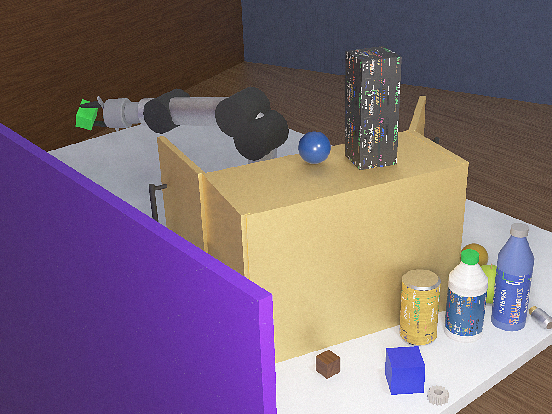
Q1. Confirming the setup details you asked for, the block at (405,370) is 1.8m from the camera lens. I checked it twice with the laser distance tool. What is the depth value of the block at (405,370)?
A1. 1.8m

